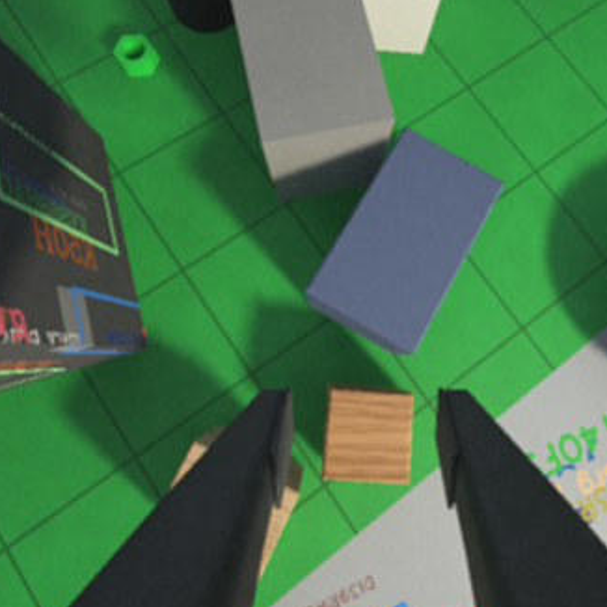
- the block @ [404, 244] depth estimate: 16.3 cm
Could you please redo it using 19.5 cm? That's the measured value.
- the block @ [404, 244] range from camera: 19.5 cm
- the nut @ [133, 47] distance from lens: 27.2 cm
